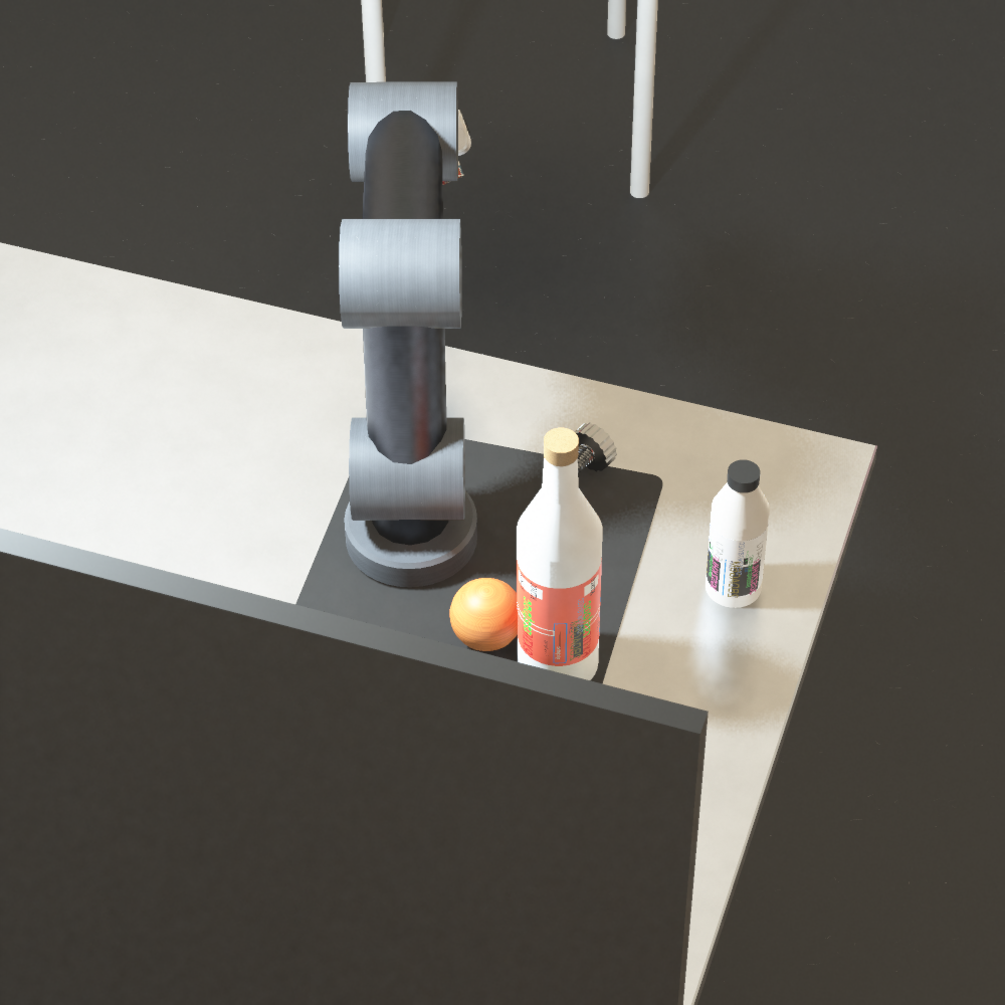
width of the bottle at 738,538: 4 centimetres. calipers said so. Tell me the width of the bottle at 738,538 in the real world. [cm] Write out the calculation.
Real span = 4.0 cm (your figure)
So the width is 4.0 cm.
